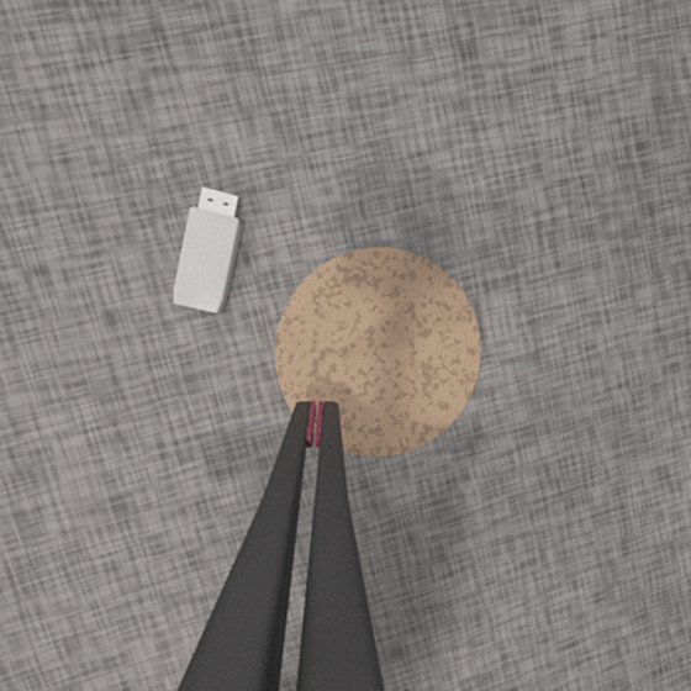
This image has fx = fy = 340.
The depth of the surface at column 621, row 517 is 177 mm.
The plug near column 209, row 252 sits 136 mm from the camera.
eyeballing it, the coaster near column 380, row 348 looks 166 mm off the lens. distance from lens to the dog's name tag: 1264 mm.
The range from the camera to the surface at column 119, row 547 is 148 mm.
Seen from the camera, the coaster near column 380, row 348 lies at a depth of 151 mm.
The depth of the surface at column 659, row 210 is 168 mm.
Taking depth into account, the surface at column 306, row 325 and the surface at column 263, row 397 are 38 mm apart.
